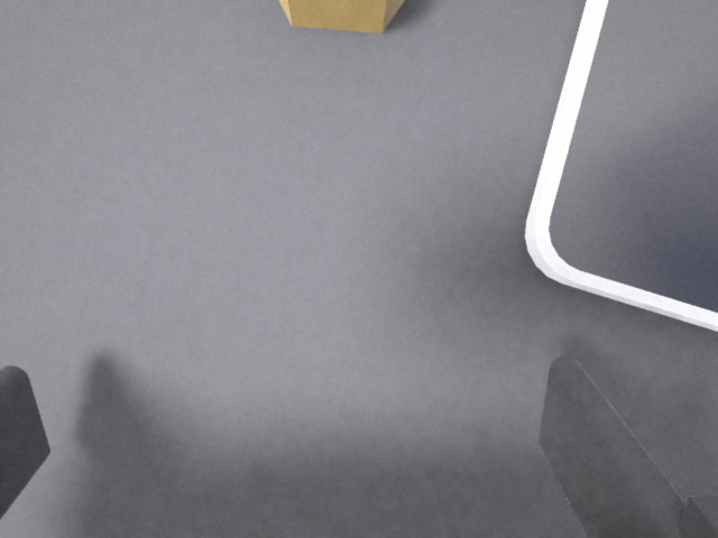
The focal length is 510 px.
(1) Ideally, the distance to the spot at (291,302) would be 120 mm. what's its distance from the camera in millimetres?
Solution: The camera sees the spot at (291,302) at a depth of 101 mm.
